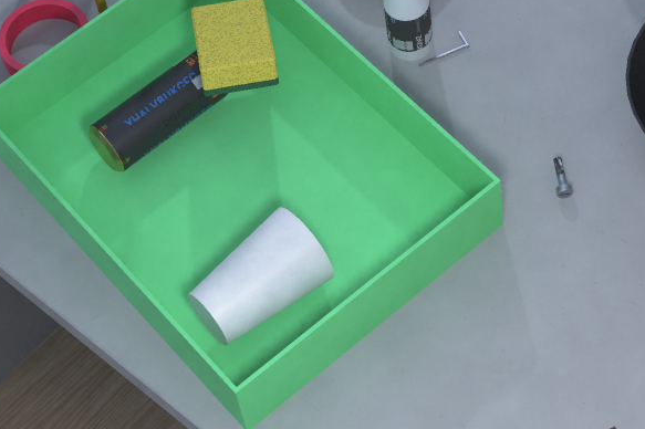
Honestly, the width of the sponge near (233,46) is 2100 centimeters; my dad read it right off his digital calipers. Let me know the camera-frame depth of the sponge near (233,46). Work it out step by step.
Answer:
2100 centimeters can't be right, so I'll go by the picture.
Real size ≈ 6.9 cm
Edge pixels: (197, 52), (271, 40)
Apparent size = √((271 − 197)² + (52 − 40)²) = 75 px
Focal length ≈ 1980 px
Distance = focal length × real size / apparent size = 1980 × 6.9 / 75 = 182.2 cm
